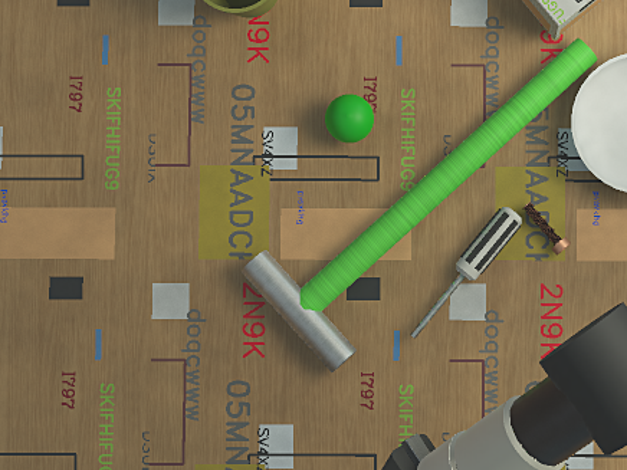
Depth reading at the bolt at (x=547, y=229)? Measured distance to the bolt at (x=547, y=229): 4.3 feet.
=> 4.3 feet.
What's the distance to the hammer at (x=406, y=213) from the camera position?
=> 4.3 feet.
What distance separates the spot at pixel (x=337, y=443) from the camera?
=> 4.4 feet.
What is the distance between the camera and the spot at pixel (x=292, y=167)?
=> 4.4 feet.
